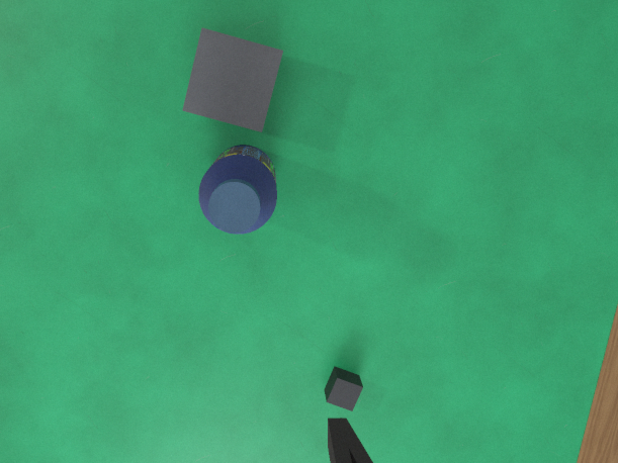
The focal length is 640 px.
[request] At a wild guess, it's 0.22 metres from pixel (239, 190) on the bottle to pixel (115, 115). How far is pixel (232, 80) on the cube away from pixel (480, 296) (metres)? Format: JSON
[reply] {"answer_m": 0.272}
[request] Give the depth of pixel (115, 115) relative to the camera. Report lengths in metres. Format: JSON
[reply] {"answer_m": 0.487}
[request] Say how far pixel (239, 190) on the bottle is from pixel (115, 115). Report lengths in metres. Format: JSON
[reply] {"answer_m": 0.178}
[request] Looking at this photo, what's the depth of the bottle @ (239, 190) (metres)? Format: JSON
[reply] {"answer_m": 0.364}
